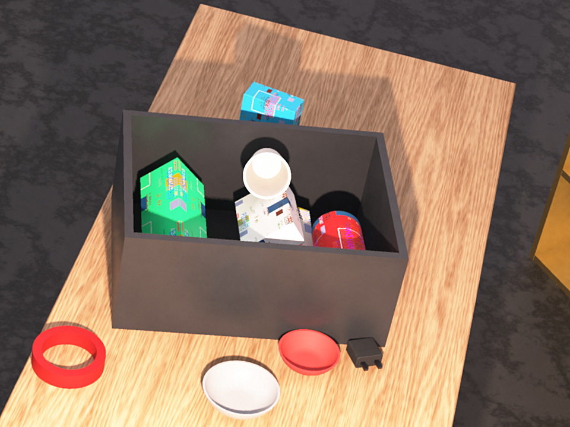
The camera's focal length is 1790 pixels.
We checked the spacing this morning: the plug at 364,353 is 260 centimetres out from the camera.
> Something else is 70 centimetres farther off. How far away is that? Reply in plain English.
That comes to 330 centimetres.
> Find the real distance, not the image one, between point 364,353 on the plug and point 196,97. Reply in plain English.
I get 68 centimetres.
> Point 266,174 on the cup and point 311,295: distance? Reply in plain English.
Straight line: 25 centimetres.
